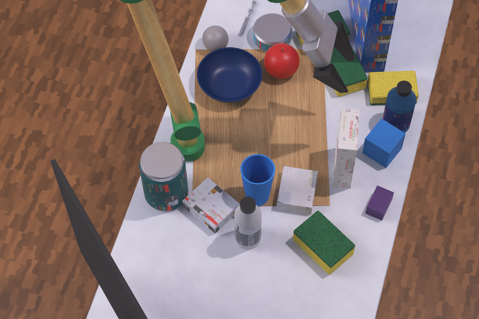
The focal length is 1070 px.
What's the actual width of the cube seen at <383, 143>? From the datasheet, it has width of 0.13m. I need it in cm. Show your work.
Actual size = 13.0 cm, as given
There's nothing to calculate: the width is 13.0 cm.
